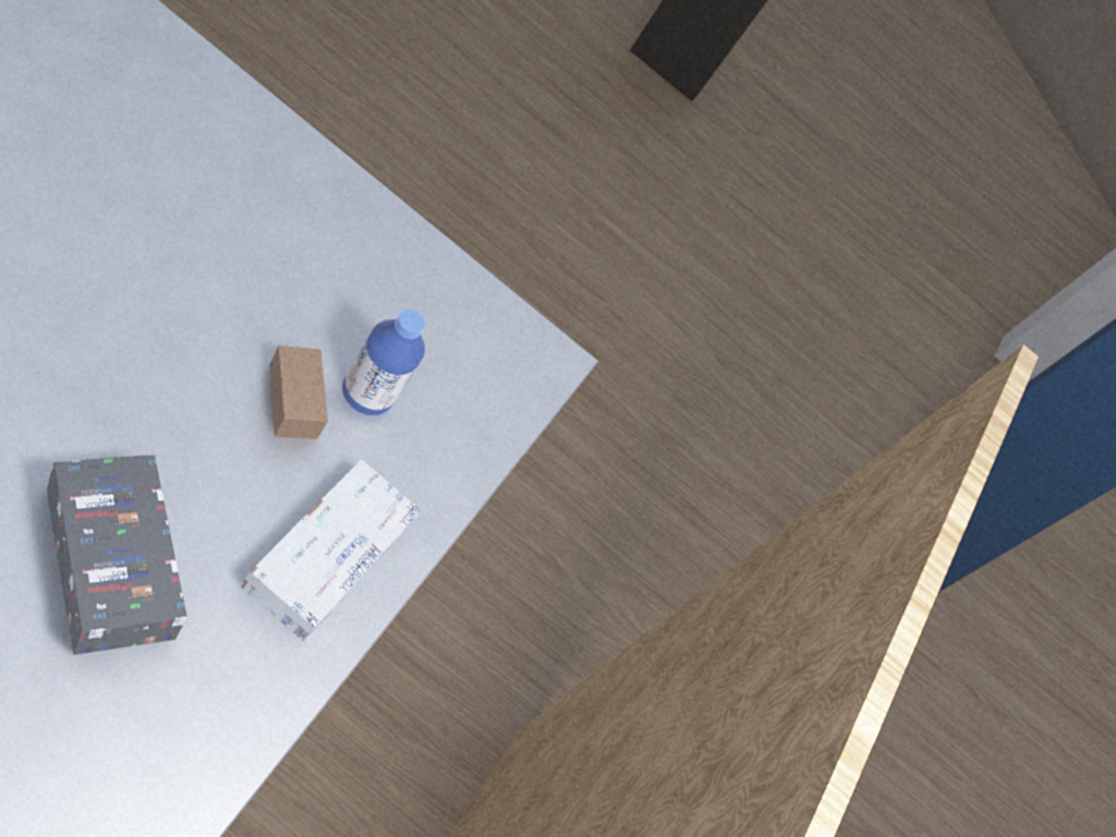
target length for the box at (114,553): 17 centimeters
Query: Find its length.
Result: 18 centimeters
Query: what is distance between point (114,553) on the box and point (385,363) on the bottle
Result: 35 centimeters
